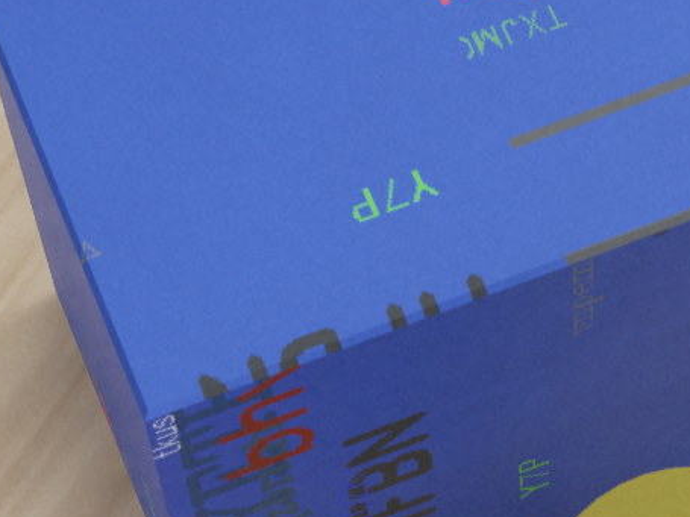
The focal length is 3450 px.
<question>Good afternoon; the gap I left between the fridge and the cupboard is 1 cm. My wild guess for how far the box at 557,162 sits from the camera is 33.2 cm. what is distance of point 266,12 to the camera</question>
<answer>41.1 cm</answer>
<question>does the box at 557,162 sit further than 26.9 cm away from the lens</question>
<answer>yes</answer>
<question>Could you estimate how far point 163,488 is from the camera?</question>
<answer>40.1 cm</answer>
